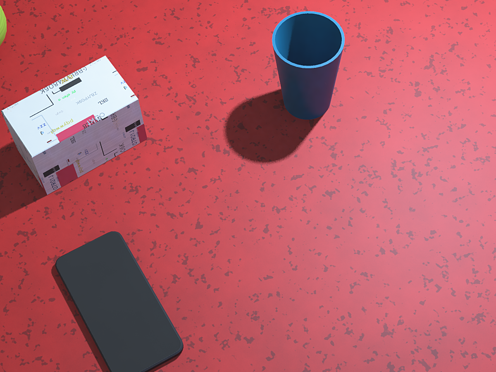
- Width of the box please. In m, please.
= 0.138
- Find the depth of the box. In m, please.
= 1.059
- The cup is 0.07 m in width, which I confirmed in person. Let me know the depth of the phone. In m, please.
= 1.044
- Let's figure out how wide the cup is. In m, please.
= 0.07
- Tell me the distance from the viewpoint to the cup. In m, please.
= 1.142
